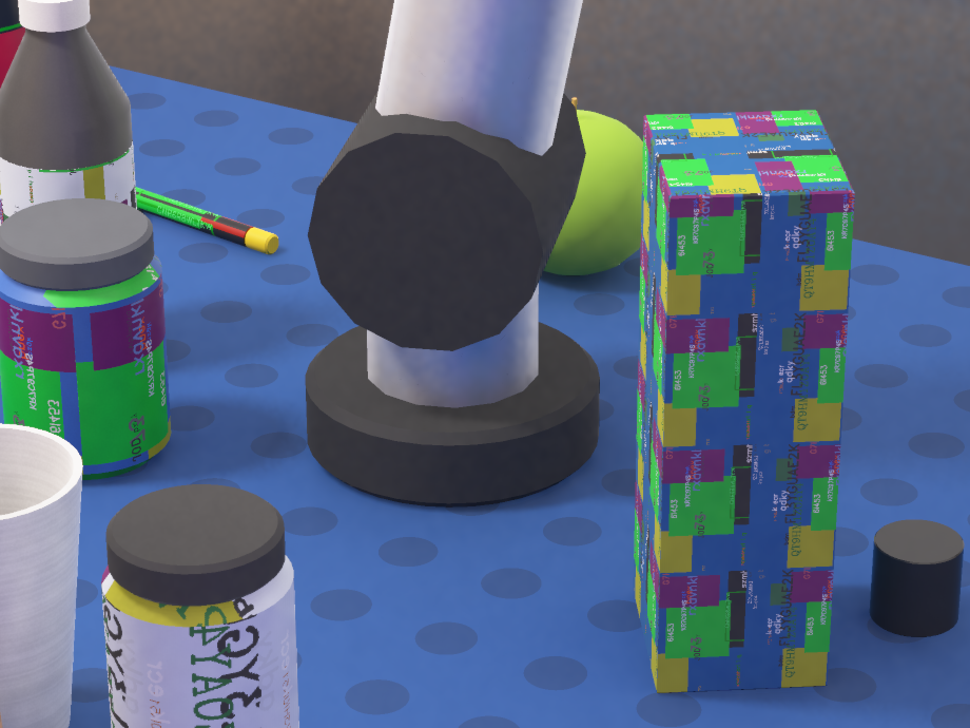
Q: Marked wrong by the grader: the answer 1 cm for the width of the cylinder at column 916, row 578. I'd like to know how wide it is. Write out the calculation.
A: Depth ≈ 118.2 cm
Edge pixels: (872, 574), (960, 581)
Size in pixels = √((960 − 872)² + (581 − 574)²) = 88 px
Focal length ≈ 3080 px
Actual size = depth × size in pixels ÷ focal length = 118.2 × 88 ÷ 3080 = 3.4 cm
